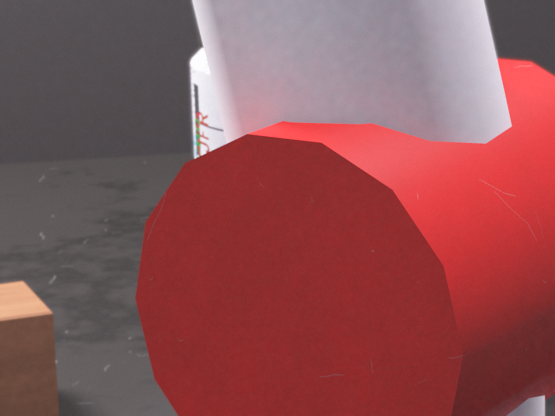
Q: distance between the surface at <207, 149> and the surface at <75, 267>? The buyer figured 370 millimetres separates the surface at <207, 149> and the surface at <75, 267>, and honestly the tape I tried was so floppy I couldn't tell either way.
Straight line: 188 millimetres.

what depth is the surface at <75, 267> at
That's 954 millimetres.

